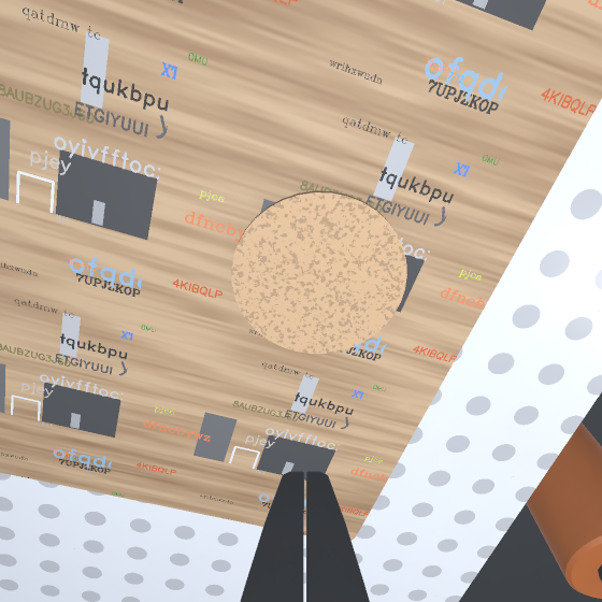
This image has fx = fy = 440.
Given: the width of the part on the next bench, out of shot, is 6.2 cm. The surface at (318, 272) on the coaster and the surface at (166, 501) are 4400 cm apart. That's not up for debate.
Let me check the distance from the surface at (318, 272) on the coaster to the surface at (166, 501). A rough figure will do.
About 23 cm, going by the photo. Is 4400 cm a typo?
